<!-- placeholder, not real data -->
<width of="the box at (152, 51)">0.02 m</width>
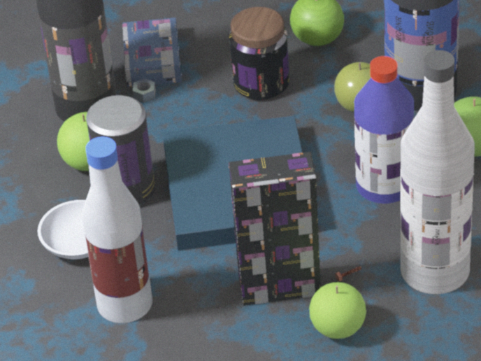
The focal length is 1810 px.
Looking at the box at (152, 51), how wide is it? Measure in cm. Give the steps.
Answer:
Depth: about 222.8 cm
Edges: (124, 54), (178, 49)
Span in pixels = sqrt((178 - 124)^2 + (54 - 49)^2) = 54 px
True span = depth * span in pixels / focal length = 222.8 * 54 / 1810 = 6.6 cm
